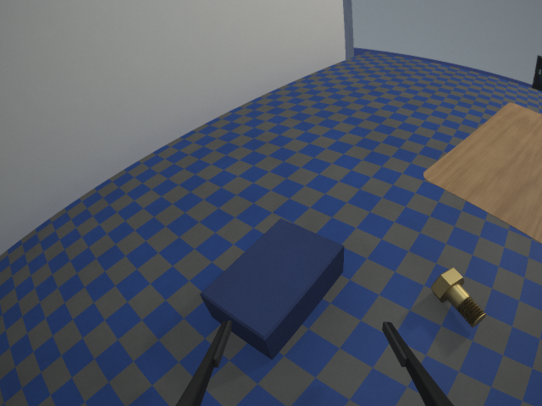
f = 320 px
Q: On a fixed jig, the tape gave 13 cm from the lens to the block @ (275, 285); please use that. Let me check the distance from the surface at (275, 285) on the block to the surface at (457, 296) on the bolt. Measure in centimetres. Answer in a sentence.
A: As the crow flies, the surface at (275, 285) on the block to the surface at (457, 296) on the bolt is 8.3 cm.
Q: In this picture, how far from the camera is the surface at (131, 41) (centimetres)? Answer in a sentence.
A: The distance between the lens and the surface at (131, 41) is 28.1 cm.
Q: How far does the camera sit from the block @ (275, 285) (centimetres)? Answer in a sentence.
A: The range from the camera to the block @ (275, 285) is 13 cm.
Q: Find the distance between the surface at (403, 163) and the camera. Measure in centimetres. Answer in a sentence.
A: Seen from the camera, the surface at (403, 163) lies at a depth of 22.5 cm.
